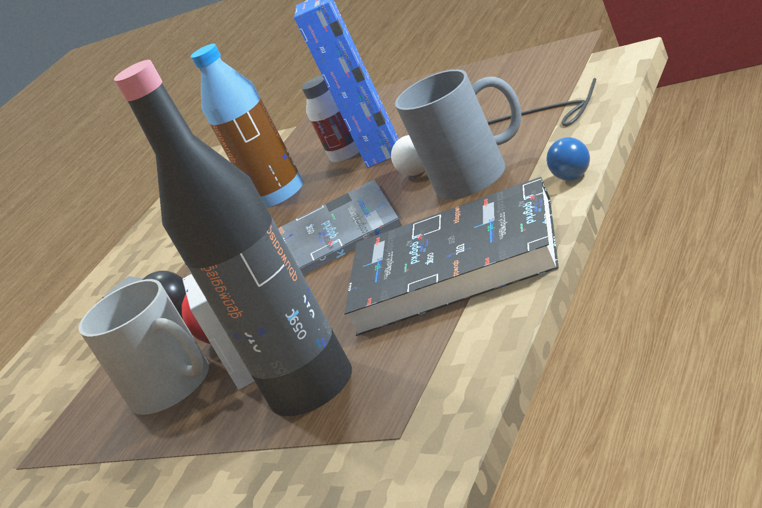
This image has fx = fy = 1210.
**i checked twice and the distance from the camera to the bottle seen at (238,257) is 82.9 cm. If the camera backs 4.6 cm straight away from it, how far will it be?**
87.5 cm

